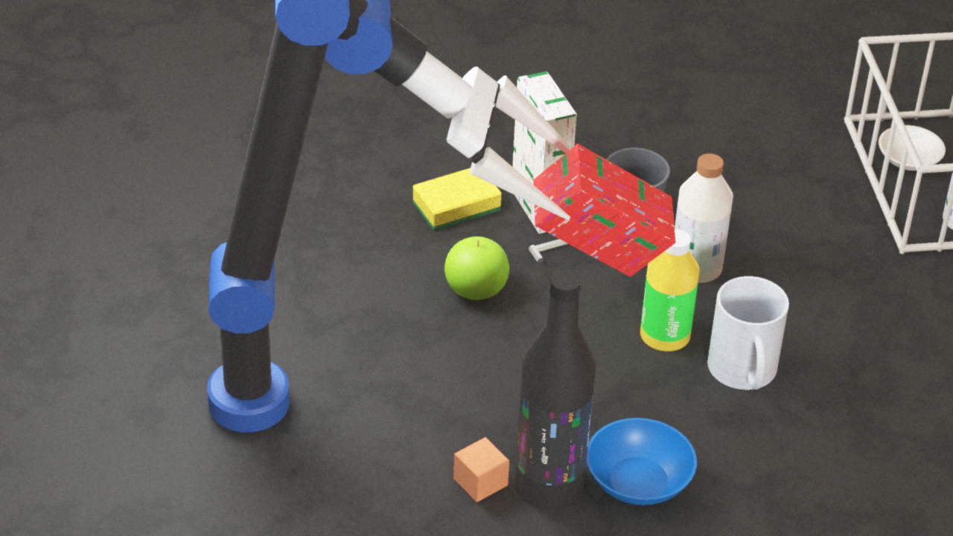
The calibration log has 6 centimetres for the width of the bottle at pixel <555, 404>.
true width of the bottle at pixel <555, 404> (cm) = 6
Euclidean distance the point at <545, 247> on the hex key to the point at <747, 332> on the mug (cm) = 26
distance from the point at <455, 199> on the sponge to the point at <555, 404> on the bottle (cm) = 41
